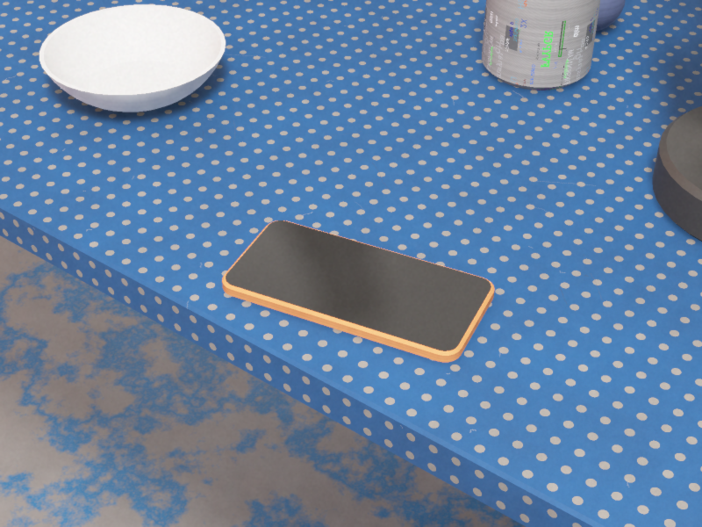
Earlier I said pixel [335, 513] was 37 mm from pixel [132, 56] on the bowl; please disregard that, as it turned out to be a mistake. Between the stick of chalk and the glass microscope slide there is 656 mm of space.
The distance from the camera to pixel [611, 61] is 921 mm.
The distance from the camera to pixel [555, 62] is 866 mm.
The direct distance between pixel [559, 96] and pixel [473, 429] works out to 346 mm.
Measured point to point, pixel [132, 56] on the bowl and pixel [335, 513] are 790 mm apart.
